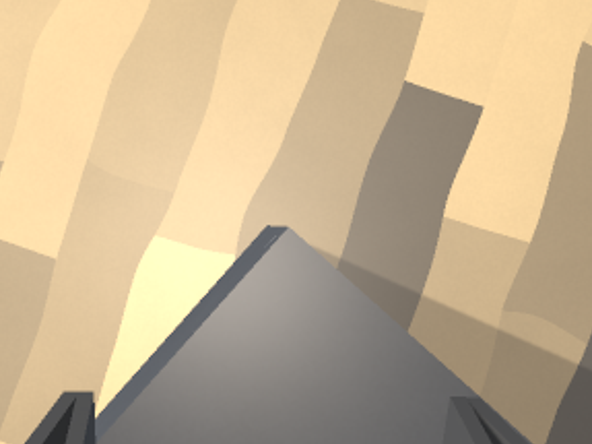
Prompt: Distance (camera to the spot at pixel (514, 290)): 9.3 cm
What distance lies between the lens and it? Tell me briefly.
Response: The camera is 9.3 cm from the spot at pixel (514, 290).

